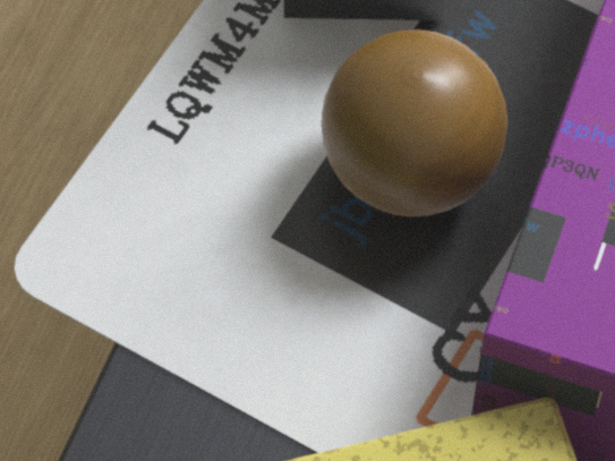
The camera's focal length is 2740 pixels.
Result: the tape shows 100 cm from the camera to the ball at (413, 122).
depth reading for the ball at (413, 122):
100 cm.
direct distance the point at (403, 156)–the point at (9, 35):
108 cm.
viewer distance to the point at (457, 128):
100 cm.
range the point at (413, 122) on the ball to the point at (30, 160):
102 cm.
